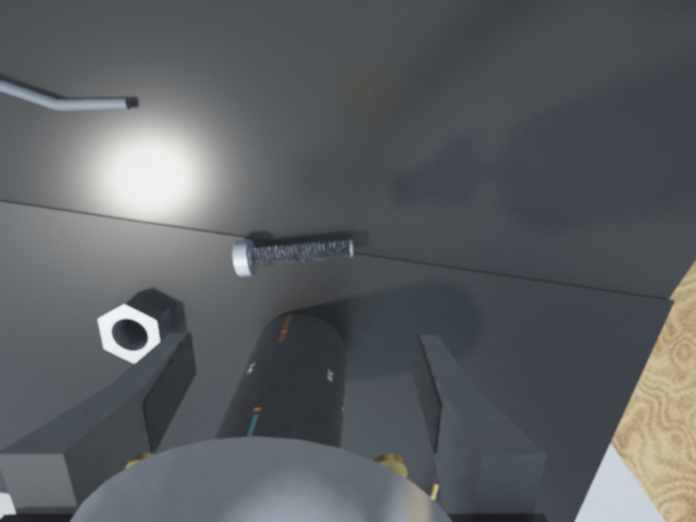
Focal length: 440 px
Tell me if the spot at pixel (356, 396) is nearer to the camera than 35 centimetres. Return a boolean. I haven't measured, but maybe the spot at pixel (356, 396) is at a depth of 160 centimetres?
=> true
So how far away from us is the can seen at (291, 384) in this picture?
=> 19 centimetres
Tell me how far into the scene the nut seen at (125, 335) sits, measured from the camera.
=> 25 centimetres
